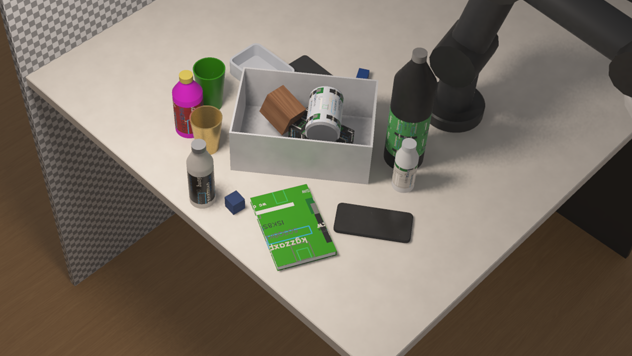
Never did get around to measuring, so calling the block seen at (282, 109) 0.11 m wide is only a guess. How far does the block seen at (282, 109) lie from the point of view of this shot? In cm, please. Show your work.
True size ≈ 8.3 cm
Edges: (267, 94), (294, 122)
Apparent size = √((294 − 267)² + (122 − 94)²) = 39 px
Focal length ≈ 990 px
Depth = focal length × true size ÷ apparent size = 990 × 8.3 ÷ 39 = 210.7 cm
